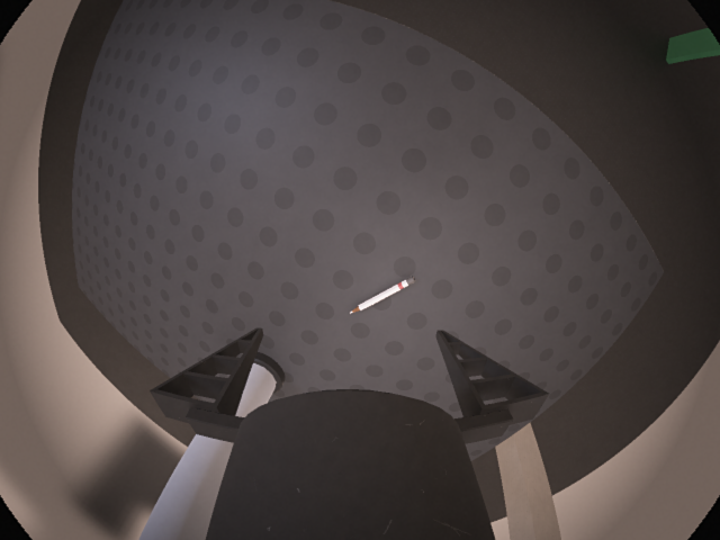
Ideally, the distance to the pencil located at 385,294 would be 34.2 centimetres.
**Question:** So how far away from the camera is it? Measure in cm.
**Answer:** 33

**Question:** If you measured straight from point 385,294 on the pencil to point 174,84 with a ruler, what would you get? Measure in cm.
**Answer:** 44.7

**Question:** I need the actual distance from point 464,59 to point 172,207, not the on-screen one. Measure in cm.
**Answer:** 45.4

